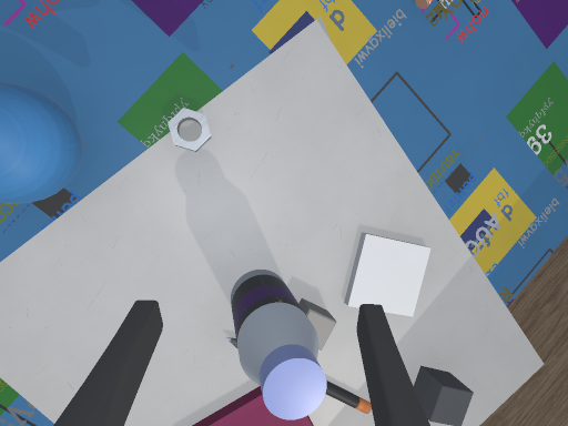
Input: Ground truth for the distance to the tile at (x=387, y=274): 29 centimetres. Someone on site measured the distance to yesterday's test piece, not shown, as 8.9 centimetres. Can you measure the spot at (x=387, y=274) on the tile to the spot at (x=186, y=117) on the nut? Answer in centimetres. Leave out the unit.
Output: 19.8
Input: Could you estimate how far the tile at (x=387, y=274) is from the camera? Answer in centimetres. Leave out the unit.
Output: 29
